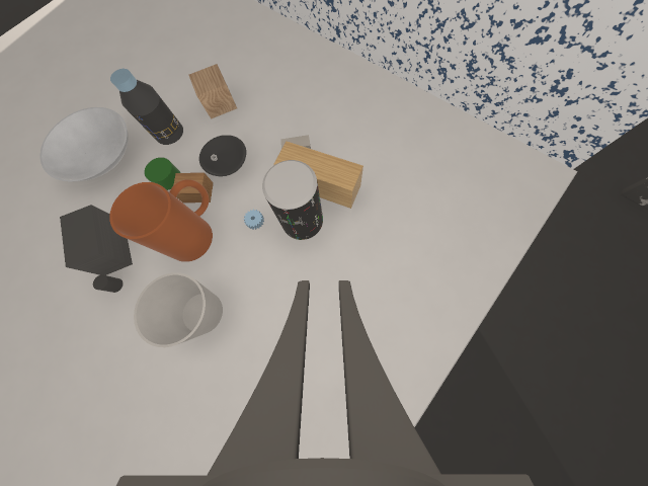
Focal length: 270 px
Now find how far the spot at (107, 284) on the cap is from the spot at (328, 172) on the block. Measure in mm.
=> I get 358 mm.
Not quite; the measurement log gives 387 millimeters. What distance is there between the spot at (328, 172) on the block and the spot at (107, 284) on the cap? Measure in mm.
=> Based on your figure, 387 mm.
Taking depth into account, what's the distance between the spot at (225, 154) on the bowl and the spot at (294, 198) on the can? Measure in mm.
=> It comes to 261 mm.
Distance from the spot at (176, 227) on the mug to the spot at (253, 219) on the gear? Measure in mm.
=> I get 131 mm.
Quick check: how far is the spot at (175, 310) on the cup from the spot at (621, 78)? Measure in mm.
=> Straight line: 737 mm.
